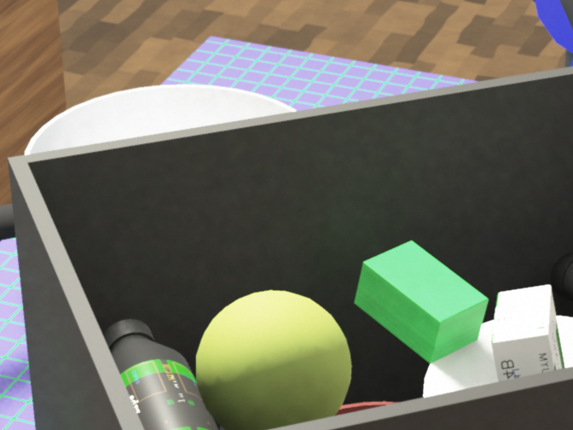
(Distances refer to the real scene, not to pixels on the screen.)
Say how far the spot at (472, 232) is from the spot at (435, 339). 13.2 cm
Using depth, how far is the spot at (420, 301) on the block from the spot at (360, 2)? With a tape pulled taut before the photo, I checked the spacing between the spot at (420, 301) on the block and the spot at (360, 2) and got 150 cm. 150 cm
